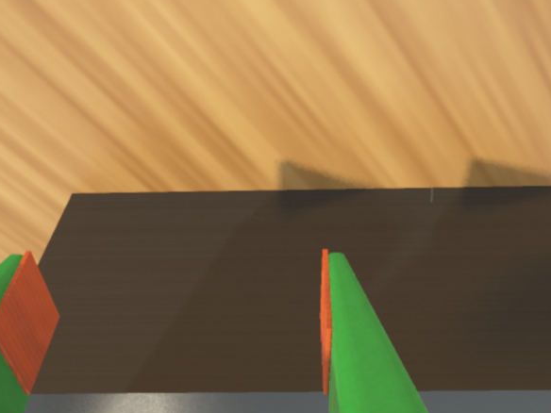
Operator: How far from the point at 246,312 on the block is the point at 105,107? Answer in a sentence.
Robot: In the real scene, the point at 246,312 on the block and the point at 105,107 are separated by 6.1 centimetres, point to point.
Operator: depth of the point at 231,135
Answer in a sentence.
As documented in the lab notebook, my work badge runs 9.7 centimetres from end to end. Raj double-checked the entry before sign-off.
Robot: The distance between the lens and the point at 231,135 is 14.5 centimetres.
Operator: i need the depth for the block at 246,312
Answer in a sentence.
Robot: The depth of the block at 246,312 is 12.3 centimetres.
